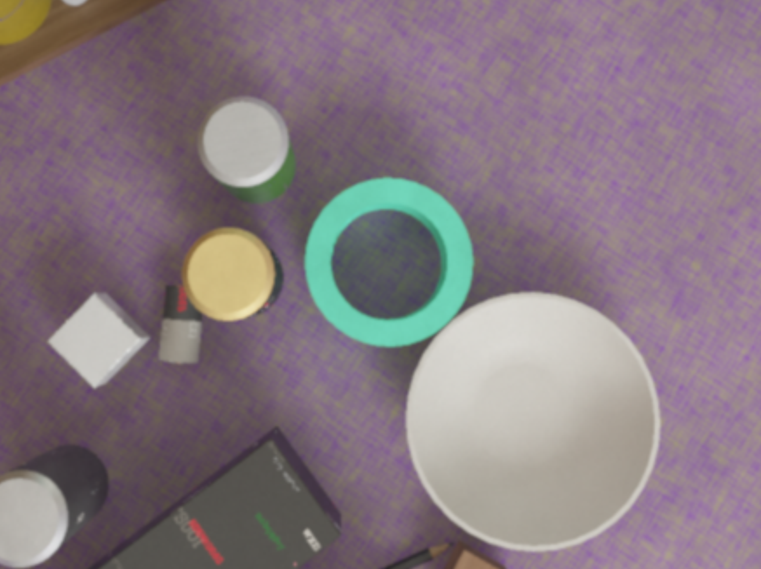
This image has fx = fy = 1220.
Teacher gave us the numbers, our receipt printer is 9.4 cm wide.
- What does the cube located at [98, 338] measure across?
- 4.6 cm.
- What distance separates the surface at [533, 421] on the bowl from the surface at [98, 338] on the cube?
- 29.4 cm.
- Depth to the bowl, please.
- 81.6 cm.
